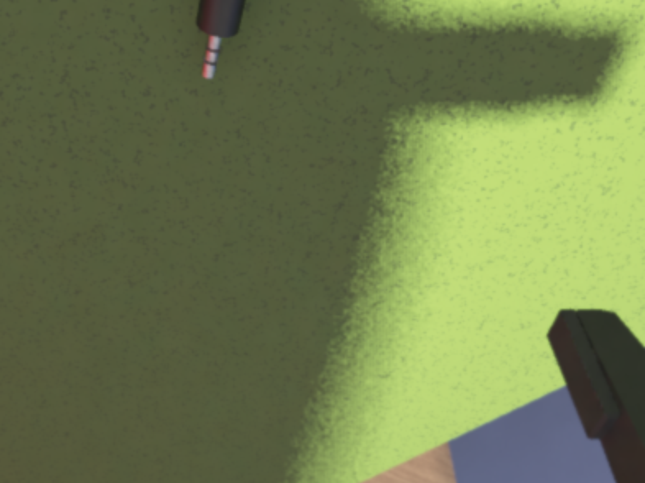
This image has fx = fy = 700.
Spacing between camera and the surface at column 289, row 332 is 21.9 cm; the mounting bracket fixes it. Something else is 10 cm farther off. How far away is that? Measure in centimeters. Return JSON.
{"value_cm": 31.9}
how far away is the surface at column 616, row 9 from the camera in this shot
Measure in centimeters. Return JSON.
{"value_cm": 14.7}
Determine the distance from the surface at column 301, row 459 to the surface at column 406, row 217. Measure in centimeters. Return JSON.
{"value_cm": 13.5}
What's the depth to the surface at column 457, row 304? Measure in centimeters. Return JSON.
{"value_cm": 21.3}
